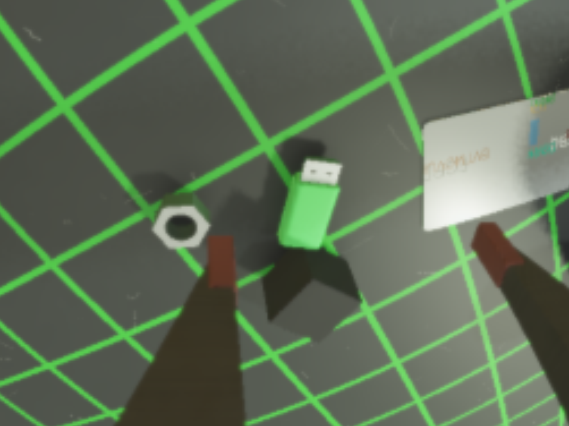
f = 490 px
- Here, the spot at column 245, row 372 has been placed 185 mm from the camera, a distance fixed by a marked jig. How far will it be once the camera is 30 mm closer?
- 155 mm
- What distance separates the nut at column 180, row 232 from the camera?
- 139 mm
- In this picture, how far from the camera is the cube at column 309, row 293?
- 137 mm
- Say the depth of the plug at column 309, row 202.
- 135 mm
